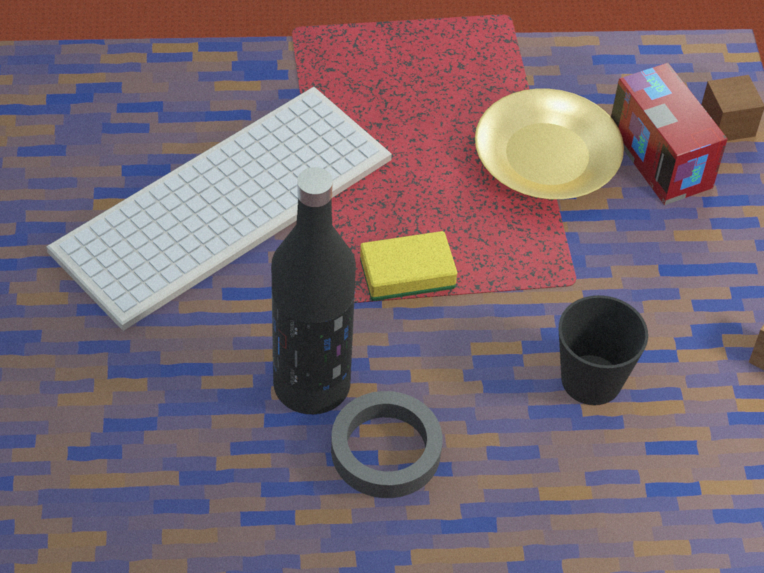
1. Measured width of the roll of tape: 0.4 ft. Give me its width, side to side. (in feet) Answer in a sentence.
The width of the roll of tape is 0.4 ft.
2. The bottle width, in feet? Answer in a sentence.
The true width of the bottle is 0.3 ft.
